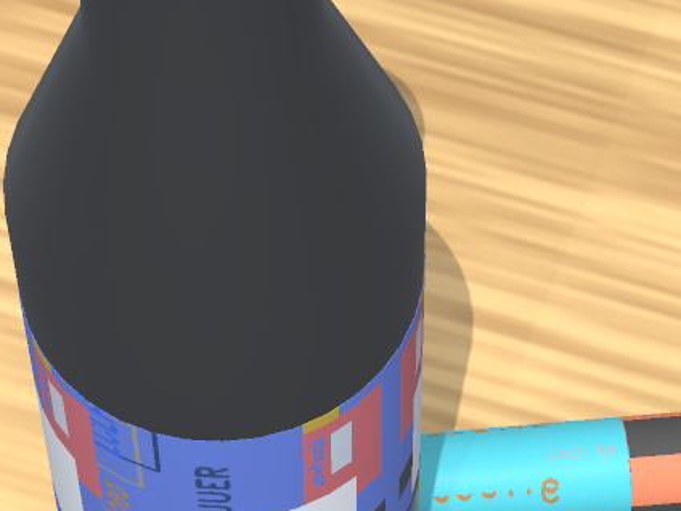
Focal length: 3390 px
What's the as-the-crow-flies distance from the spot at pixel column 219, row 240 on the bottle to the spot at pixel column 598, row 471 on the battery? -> 15.8 cm
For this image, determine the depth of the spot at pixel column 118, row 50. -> 43 cm
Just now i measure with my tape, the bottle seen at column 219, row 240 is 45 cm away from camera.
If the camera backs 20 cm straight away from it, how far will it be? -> 65 cm
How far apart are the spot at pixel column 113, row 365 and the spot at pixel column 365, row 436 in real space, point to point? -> 4.8 cm
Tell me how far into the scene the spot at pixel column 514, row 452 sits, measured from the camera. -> 59.1 cm
